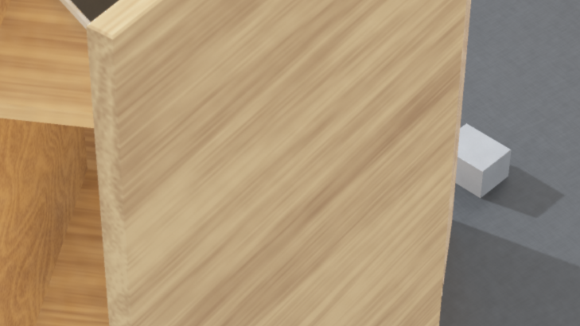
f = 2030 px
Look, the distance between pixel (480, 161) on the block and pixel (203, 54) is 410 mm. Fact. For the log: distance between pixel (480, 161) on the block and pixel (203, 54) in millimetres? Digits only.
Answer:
410
